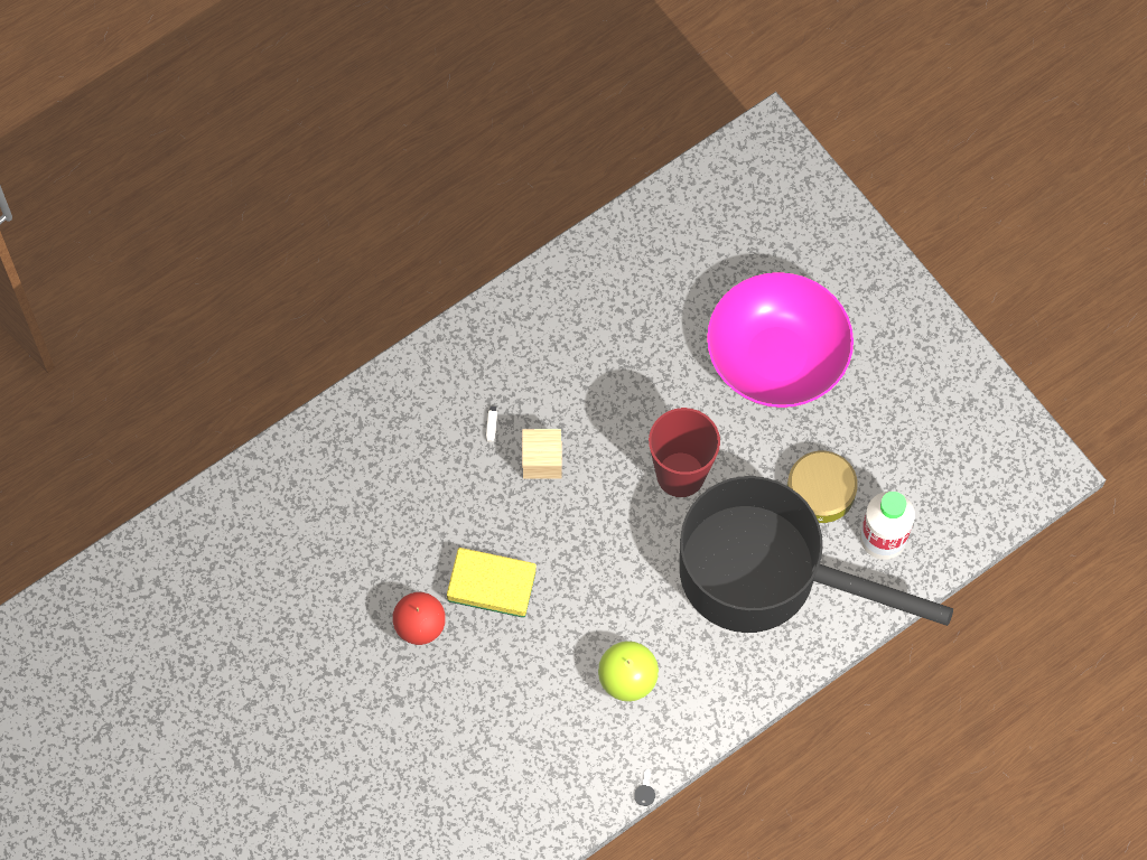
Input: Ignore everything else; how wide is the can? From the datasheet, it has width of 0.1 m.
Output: 0.1 m
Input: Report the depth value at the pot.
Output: 4.2 m
